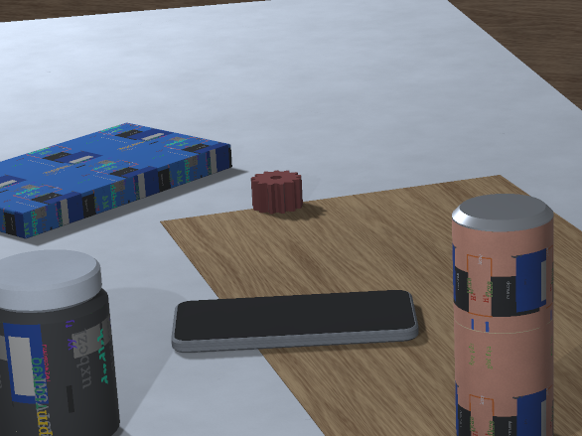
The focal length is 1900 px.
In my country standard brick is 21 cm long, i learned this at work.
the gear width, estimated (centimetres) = 3.8
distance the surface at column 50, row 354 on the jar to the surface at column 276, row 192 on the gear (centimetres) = 44.6
